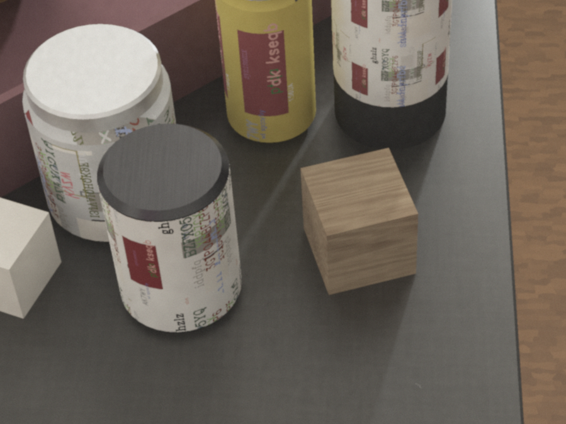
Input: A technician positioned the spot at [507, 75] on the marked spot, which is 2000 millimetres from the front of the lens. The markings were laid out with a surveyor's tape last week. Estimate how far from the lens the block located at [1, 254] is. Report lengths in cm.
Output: 73.2
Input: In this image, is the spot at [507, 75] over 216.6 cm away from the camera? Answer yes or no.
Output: No.
